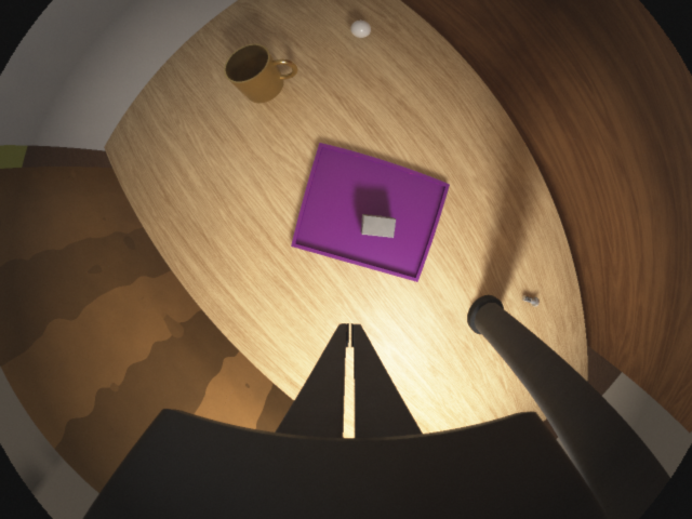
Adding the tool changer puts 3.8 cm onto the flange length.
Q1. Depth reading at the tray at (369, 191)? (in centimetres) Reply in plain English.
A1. The tray at (369, 191) sits about 42 cm away.

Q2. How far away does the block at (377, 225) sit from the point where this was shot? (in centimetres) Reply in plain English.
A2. I'd estimate 39 cm.

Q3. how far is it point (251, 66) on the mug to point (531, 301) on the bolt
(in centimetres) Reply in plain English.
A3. About 78 cm apart.

